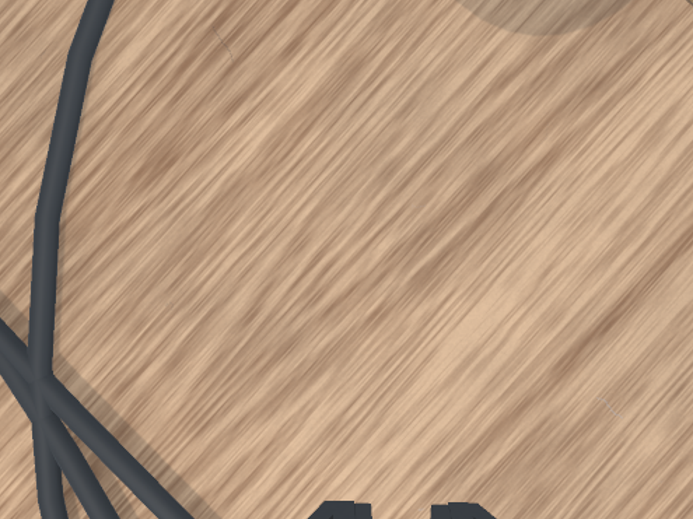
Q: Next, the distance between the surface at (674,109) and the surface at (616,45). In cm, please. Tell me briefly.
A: Estimated: 2.5 cm.
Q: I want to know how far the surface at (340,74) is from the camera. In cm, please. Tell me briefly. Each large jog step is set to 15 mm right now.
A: 21.7 cm or so.
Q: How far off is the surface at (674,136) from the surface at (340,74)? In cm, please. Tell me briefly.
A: Approximately 9.7 cm.
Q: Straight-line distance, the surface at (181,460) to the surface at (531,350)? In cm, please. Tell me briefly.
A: The distance is about 10.4 cm.
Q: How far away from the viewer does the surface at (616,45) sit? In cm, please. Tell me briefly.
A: About 21.5 cm from the camera.
